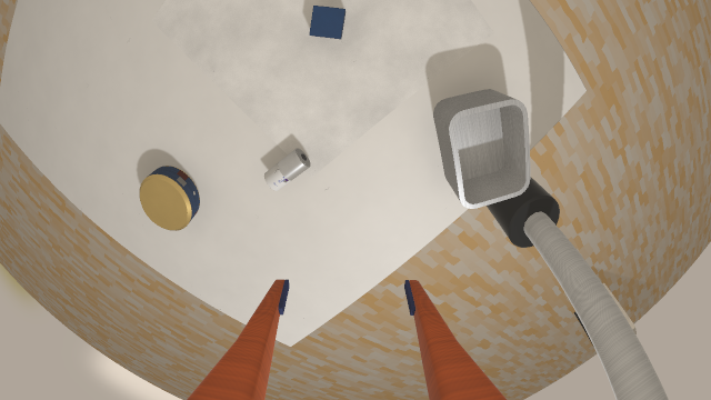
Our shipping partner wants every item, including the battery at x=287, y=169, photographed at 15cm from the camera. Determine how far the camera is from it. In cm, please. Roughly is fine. 32cm
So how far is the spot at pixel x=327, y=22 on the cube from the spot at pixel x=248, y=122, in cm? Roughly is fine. 14cm
